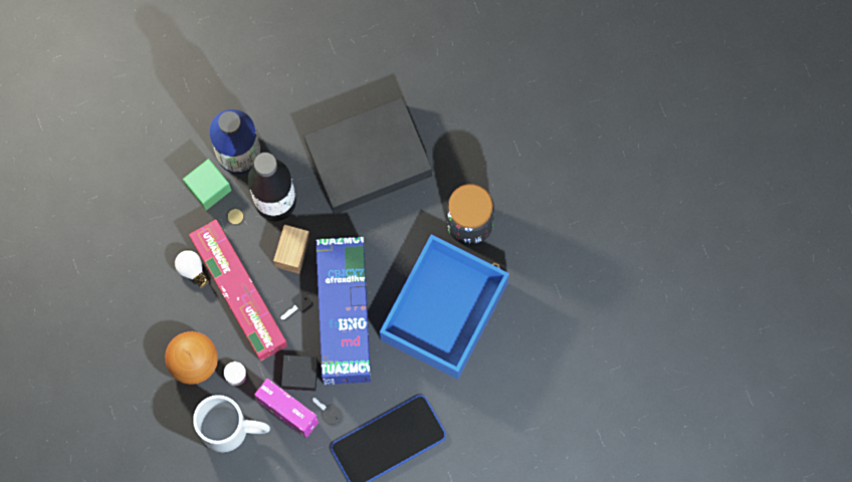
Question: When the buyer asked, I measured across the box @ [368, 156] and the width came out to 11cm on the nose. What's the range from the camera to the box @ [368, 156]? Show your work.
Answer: True span = 11.0 cm (as stated)
Endpoints: (319, 175), (418, 136)
Span in pixels = sqrt((418 - 319)**2 + (175 - 136)**2) = 106 px
Focal length ~ 2780 px
Depth = focal length * true span / span in pixels = 2780 * 11.0 / 106 = 288.5 cm
